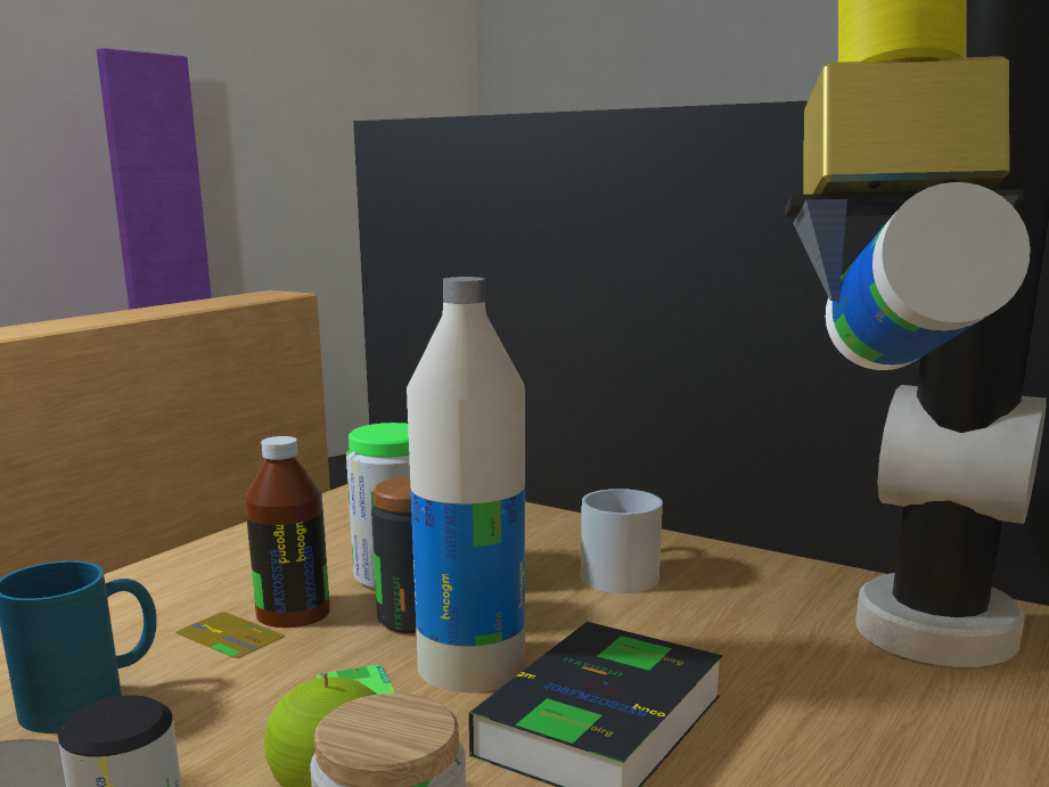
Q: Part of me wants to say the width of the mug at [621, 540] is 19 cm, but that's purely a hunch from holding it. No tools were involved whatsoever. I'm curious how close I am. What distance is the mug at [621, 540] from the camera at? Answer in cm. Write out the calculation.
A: True size ≈ 7.4 cm
Edges: (581, 539), (660, 542)
Size in pixels = √((660 - 581)² + (542 - 539)²) = 79 px
Focal length ≈ 1010 px
Depth = focal length · true size / size in pixels = 1010 · 7.4 / 79 = 94.6 cm
